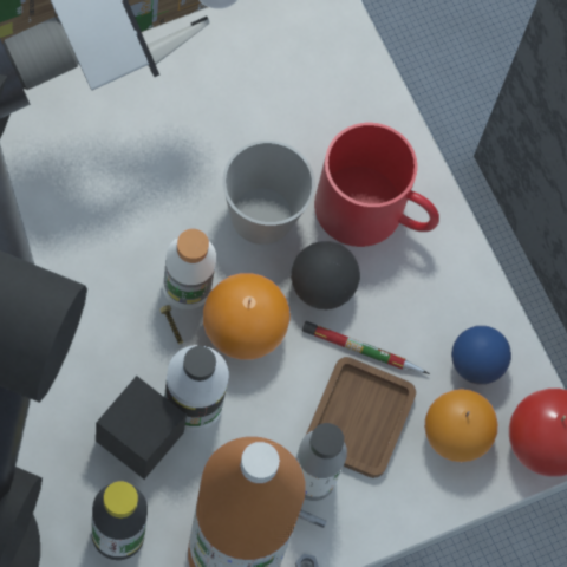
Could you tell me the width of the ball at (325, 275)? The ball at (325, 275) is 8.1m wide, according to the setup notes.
8.1m can't be right. It looks like about 0.07m.
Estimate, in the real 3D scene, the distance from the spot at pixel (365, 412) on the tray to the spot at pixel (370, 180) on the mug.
About 0.24m apart.
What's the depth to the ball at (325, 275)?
Roughly 2.09m from the viewpoint.
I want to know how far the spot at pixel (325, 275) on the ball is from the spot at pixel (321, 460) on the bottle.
0.2m or so.
